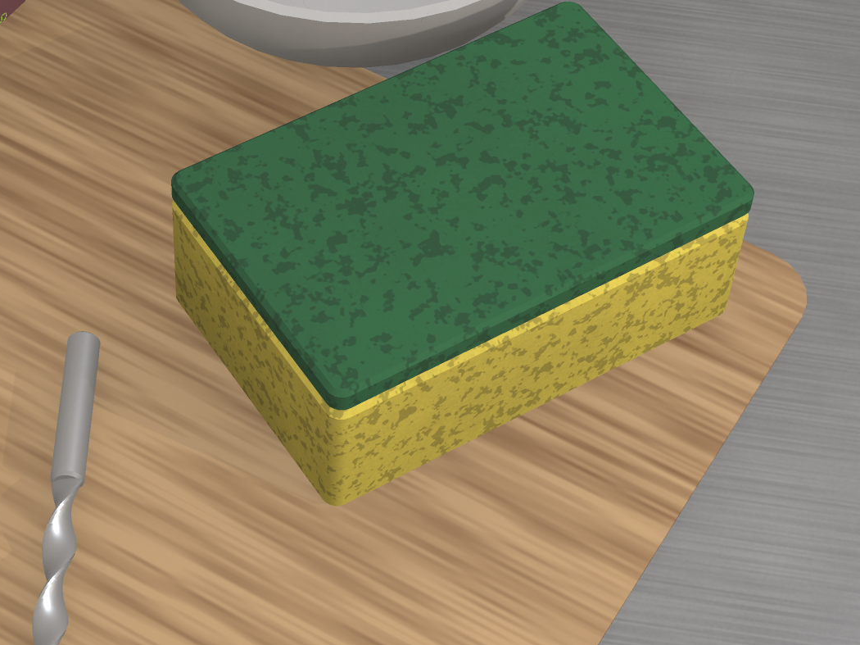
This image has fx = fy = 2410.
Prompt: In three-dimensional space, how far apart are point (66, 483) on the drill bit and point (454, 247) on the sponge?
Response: 89 millimeters

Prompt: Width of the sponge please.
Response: 73 millimeters

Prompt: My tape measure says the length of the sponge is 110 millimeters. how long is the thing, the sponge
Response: 110 millimeters

